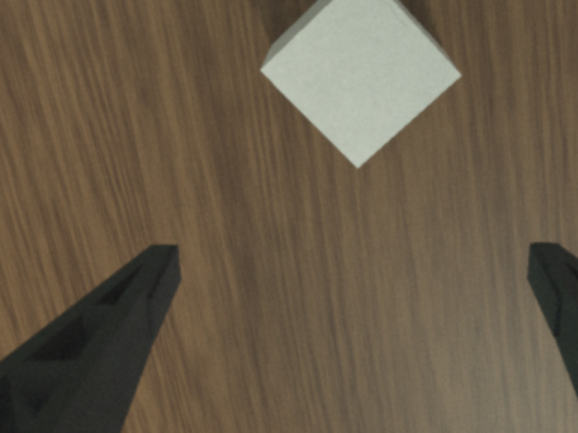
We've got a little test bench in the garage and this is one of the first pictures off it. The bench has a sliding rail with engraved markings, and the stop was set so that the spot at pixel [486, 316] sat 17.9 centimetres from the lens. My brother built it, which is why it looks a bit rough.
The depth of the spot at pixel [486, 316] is 17.9 centimetres.
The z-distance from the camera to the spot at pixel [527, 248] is 17.2 centimetres.
